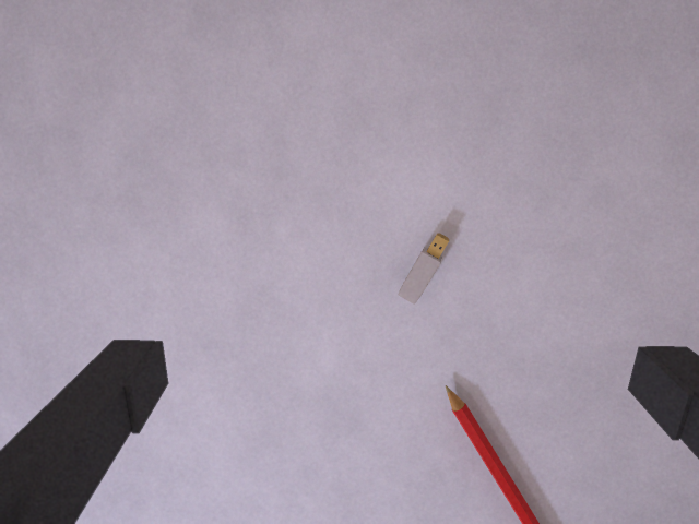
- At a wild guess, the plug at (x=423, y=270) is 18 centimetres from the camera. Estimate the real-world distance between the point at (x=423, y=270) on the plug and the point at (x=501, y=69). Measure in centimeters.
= 11.5
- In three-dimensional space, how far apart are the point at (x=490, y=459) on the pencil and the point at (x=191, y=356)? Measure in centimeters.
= 21.8
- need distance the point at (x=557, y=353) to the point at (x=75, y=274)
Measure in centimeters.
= 34
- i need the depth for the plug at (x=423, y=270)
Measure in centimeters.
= 28.4
